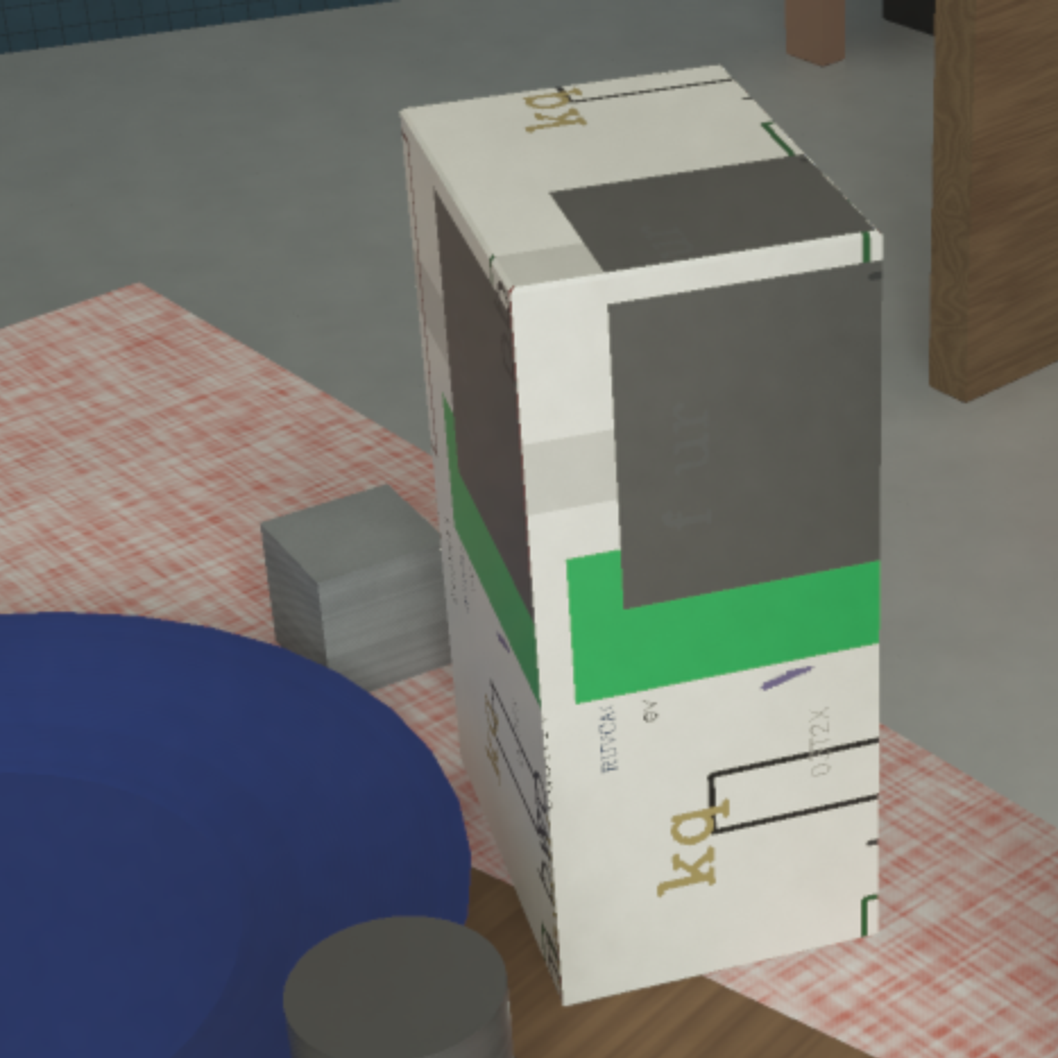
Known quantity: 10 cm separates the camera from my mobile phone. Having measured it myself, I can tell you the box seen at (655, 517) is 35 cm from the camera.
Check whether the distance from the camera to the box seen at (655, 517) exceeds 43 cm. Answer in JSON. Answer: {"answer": false}
